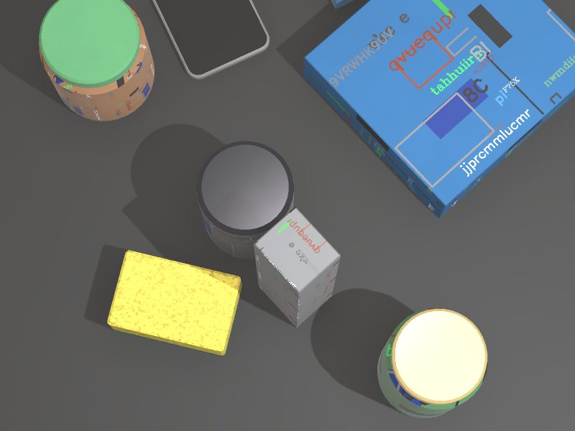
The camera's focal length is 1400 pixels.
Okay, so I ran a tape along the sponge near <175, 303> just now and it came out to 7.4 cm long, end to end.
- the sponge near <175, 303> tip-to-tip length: 7.4 cm
